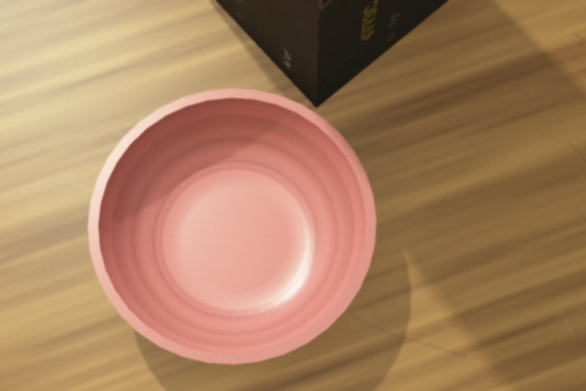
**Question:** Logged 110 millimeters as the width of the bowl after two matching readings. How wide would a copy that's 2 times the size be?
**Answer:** 220 millimeters.

